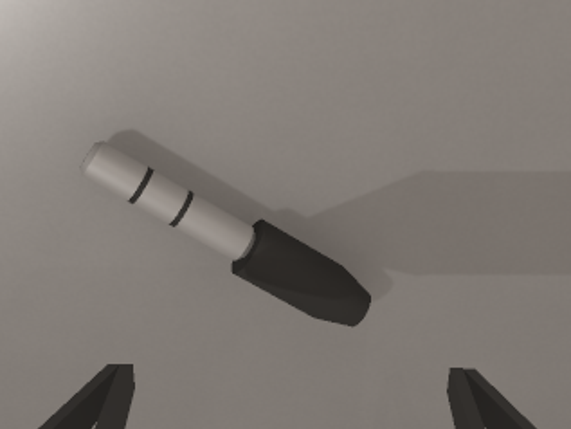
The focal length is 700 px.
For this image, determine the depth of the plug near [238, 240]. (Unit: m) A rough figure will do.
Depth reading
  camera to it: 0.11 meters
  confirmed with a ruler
No need to estimate: it's 0.11 meters.
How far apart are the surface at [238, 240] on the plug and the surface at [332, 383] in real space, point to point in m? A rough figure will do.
Straight line: 0.04 meters.
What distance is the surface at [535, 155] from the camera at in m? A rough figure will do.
That's 0.11 meters.
